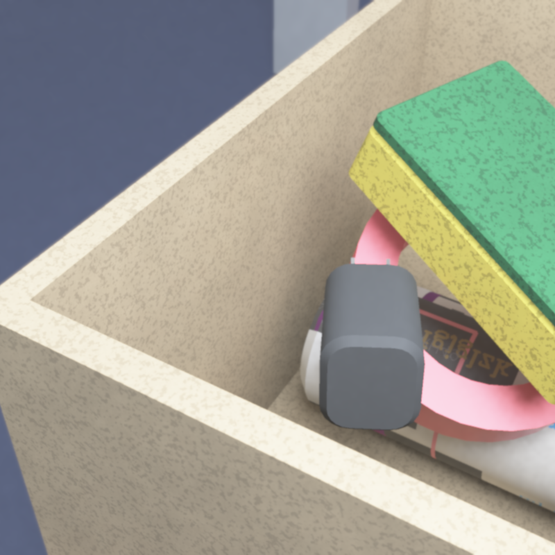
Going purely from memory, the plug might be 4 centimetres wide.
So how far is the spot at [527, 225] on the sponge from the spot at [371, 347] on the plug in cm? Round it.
7
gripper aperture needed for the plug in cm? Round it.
3
